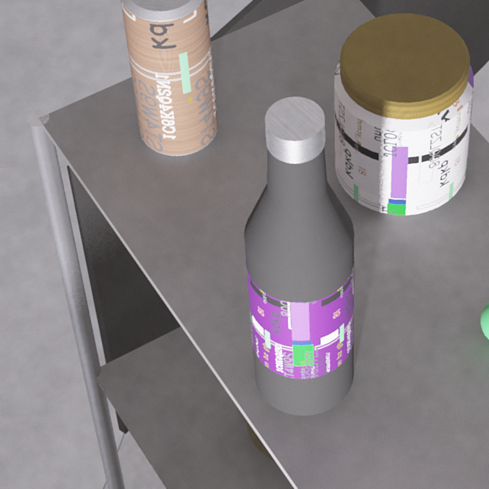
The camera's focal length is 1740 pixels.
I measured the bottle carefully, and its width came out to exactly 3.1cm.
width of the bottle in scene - 3.1cm
